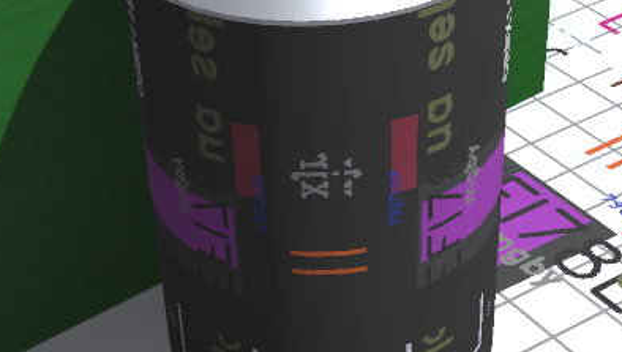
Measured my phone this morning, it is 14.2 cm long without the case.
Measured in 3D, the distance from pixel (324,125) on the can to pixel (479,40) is 3.2 cm.
